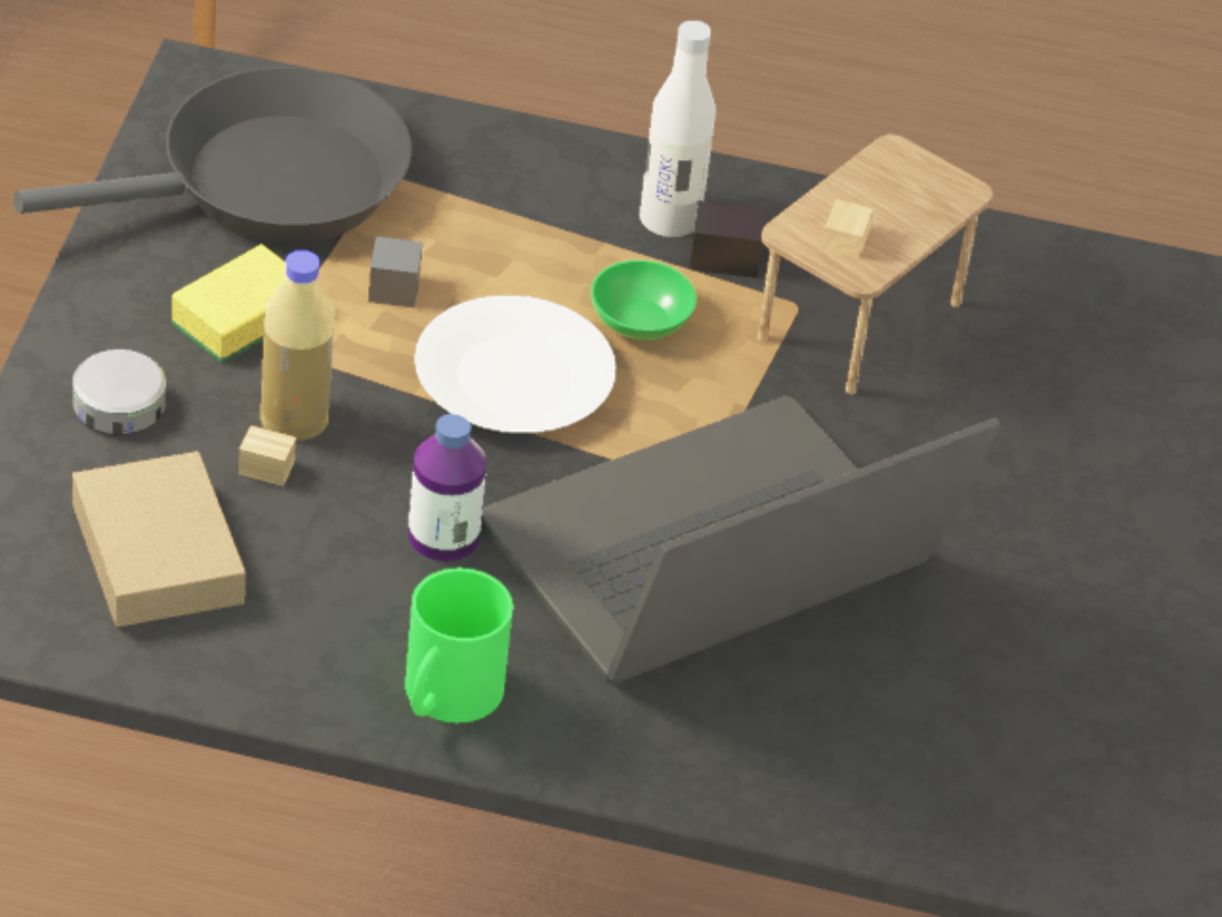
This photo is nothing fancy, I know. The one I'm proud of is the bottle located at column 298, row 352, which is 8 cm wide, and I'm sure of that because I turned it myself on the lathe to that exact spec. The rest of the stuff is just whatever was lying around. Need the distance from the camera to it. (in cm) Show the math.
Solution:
True size = 8.0 cm (from the question)
Opposite edges: (263, 344), (330, 347)
Size in pixels = sqrt((330 - 263)^2 + (347 - 344)^2) = 67 px
Focal length: about 4210 px
Depth = focal length * true size / size in pixels = 4210 * 8.0 / 67 = 502.7 cm
